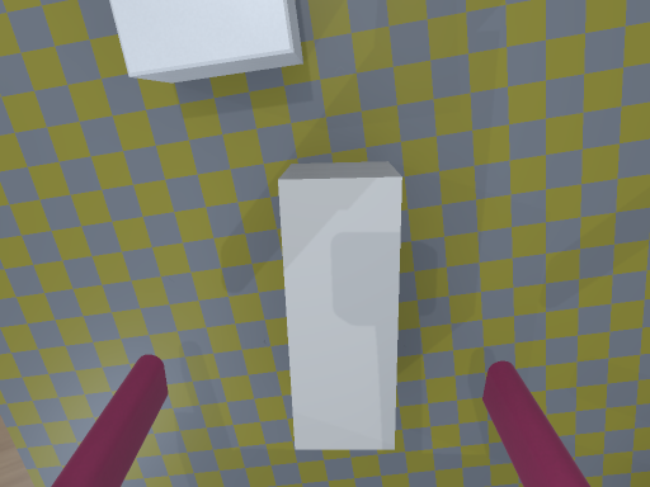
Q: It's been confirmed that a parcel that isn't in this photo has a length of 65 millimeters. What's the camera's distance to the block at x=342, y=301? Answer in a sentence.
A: It's about 121 millimeters away.
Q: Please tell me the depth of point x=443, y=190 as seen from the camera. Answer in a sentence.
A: It's roughly 143 millimeters from the lens.
